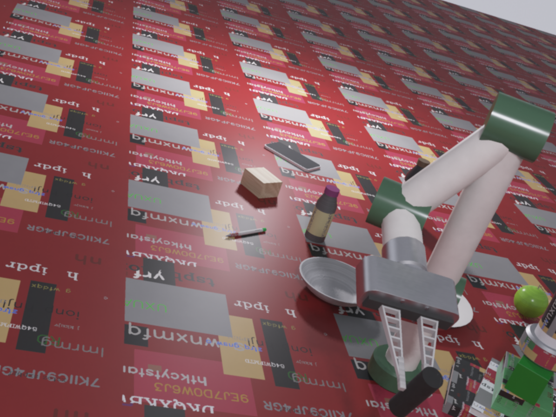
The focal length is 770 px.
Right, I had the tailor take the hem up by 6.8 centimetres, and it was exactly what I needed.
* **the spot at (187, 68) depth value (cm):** 237.8
